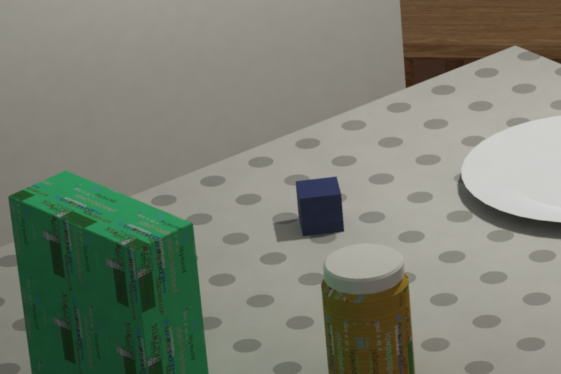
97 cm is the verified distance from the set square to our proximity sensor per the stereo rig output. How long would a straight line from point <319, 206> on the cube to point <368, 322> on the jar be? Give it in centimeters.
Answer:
around 33 cm
